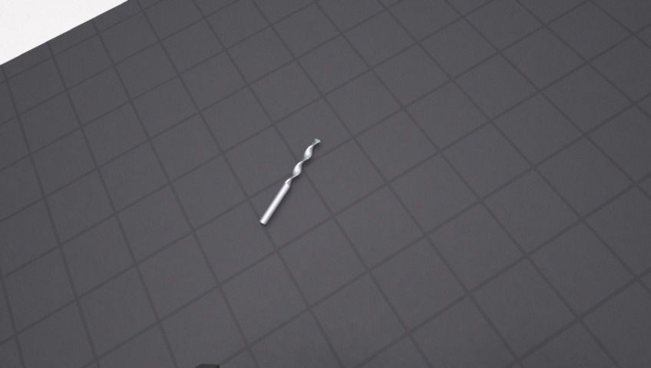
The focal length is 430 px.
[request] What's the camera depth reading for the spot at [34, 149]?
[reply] 257 mm
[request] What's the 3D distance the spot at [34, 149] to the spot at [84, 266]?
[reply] 87 mm
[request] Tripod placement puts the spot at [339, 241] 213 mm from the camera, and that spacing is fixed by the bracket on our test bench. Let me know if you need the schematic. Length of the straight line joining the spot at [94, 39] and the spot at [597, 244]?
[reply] 319 mm
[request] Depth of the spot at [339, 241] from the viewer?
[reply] 213 mm
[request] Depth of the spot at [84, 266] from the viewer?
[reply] 223 mm
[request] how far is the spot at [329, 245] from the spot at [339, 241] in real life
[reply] 5 mm
